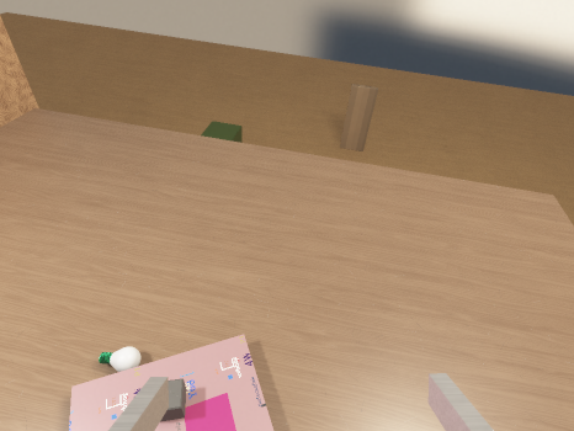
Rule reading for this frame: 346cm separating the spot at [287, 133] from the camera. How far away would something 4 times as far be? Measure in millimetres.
13840 millimetres
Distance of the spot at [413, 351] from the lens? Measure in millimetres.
591 millimetres
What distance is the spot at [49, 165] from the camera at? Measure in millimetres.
913 millimetres
